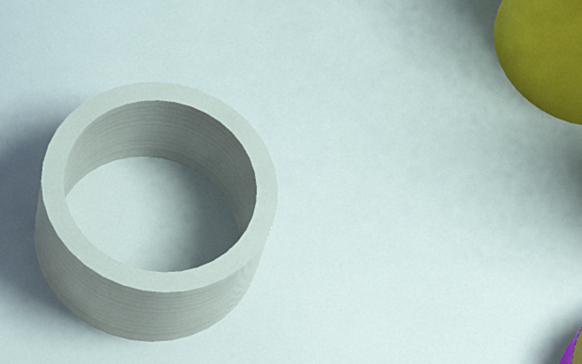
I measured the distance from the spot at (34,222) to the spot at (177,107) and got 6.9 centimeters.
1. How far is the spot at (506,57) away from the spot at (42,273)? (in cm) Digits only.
20.7
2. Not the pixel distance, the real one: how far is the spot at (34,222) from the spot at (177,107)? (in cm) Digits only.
6.9
